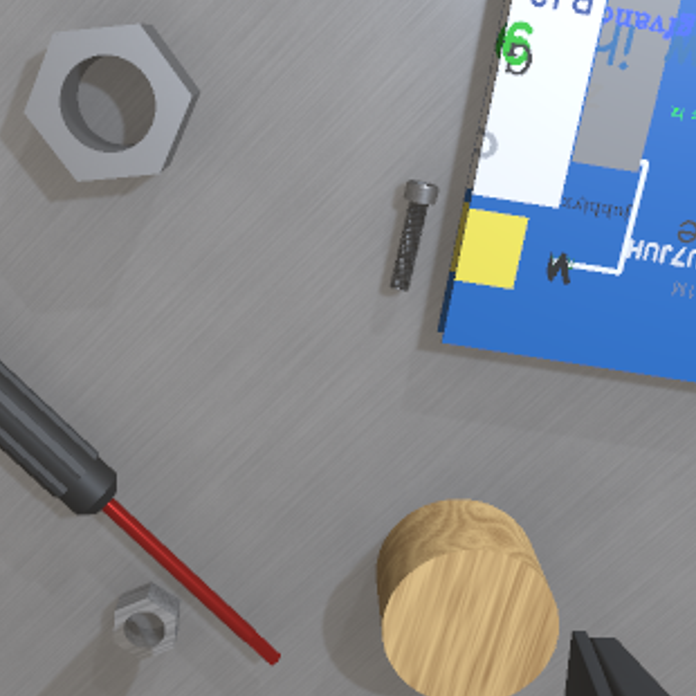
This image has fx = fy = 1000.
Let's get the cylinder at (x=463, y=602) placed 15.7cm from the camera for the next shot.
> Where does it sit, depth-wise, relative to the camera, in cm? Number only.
24.1
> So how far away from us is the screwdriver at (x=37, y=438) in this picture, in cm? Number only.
23.8
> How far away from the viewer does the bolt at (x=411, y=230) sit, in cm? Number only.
23.5
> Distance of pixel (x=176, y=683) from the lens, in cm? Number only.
27.7
